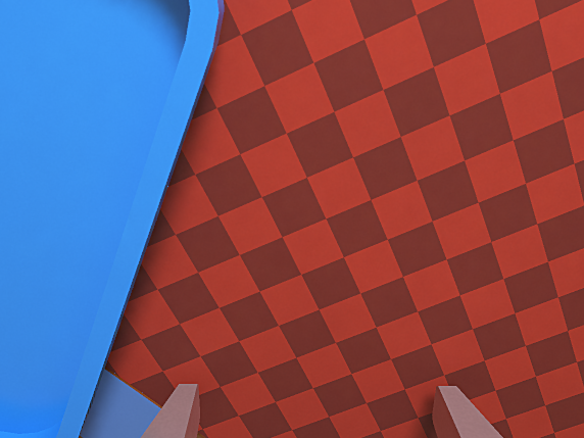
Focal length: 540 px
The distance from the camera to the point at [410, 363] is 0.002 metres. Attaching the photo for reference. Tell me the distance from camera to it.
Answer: Roughly 0.148 metres. The 0.002 metres figure must have the wrong number or unit.
